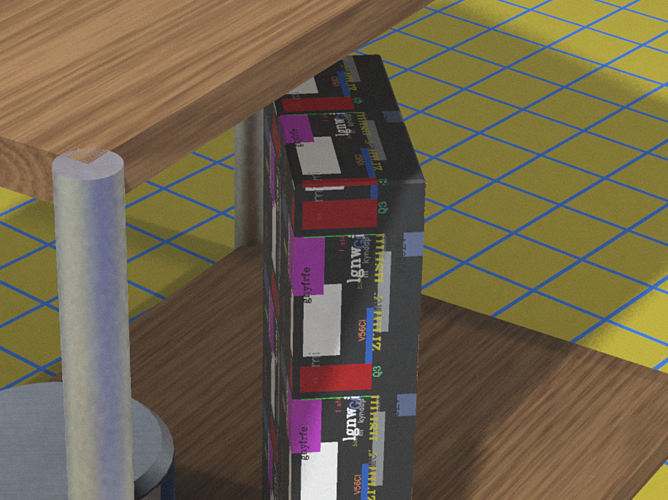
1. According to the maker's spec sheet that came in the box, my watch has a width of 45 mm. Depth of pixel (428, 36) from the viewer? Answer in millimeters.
It's about 1179 mm away.
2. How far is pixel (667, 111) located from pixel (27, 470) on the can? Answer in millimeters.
About 487 mm apart.
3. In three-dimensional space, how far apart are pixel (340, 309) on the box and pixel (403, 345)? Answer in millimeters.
Somewhere around 23 mm.
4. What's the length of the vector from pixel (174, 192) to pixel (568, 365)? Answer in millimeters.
approx 239 mm
